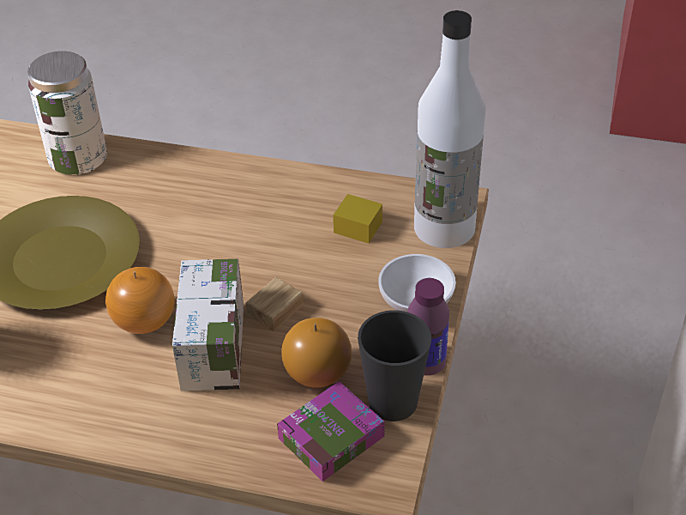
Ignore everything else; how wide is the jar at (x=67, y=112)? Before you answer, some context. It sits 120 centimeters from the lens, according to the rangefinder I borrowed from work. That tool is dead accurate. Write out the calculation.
Distance from the camera ≈ 120.0 cm (given)
Edges: (37, 120), (96, 105)
Size in pixels = √((96 − 37)² + (120 − 105)²) = 61 px
Focal length ≈ 1130 px
True size = distance from the camera × size in pixels / focal length = 120.0 × 61 / 1130 = 6.5 cm
